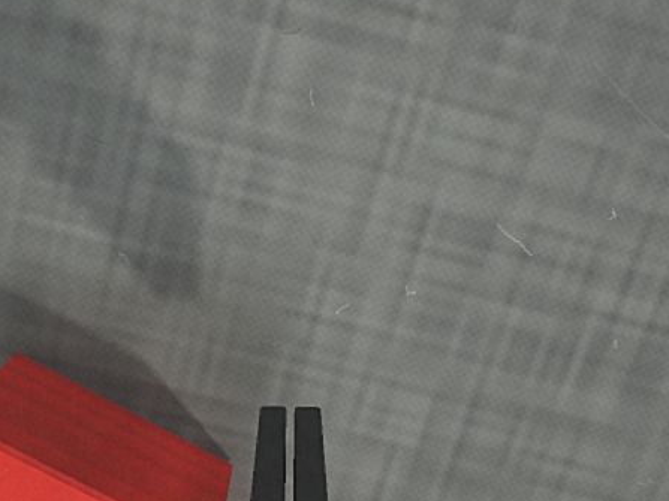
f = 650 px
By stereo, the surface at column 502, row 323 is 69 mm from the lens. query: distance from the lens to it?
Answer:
69 mm
